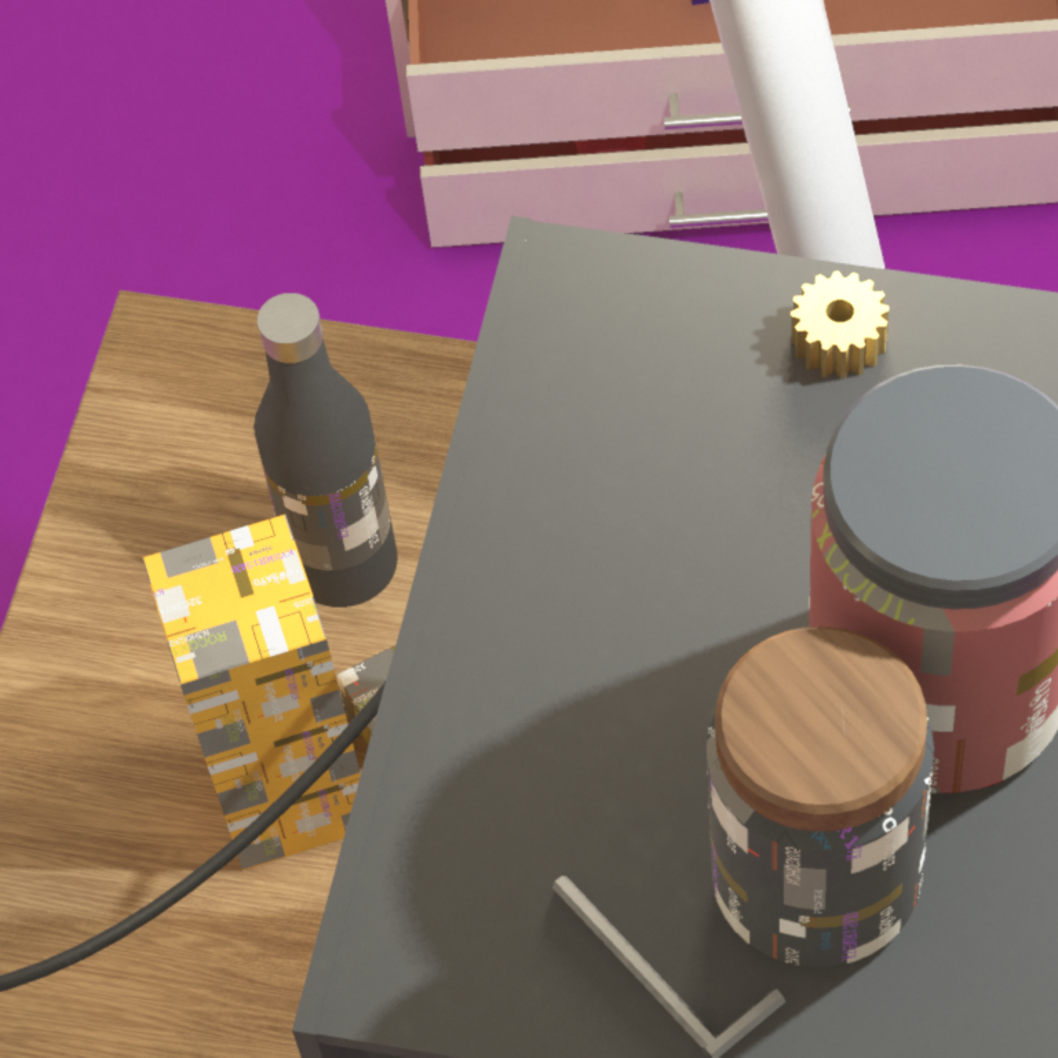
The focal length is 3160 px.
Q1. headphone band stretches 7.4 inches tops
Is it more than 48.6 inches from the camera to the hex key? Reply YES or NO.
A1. NO.

